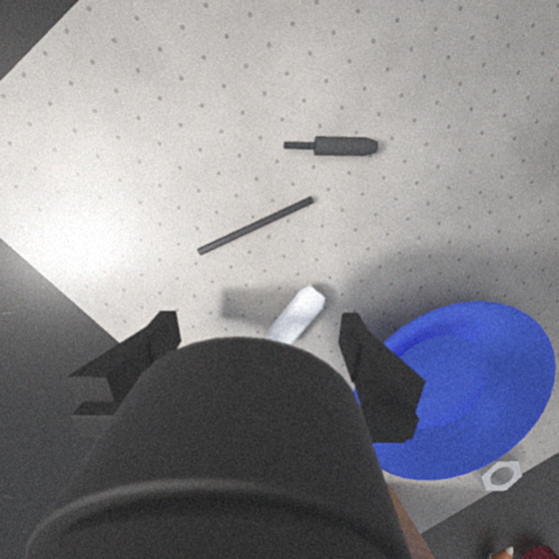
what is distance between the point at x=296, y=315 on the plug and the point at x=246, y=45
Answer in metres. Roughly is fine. 0.15 metres
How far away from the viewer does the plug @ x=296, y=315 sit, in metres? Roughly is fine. 0.16 metres
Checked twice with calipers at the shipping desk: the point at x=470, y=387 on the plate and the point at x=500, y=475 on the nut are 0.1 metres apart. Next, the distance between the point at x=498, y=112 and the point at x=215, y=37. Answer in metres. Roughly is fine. 0.17 metres
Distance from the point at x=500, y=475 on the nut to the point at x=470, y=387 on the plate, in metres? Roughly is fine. 0.1 metres
